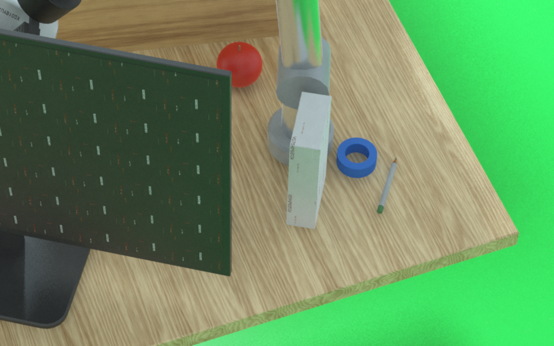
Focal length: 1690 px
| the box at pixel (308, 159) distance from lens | 2.05 m. |
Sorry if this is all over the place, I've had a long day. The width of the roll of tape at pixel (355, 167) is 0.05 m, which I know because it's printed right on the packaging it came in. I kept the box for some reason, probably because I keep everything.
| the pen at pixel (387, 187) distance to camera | 2.11 m. |
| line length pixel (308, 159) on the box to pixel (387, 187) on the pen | 0.18 m. |
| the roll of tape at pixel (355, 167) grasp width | 0.05 m. |
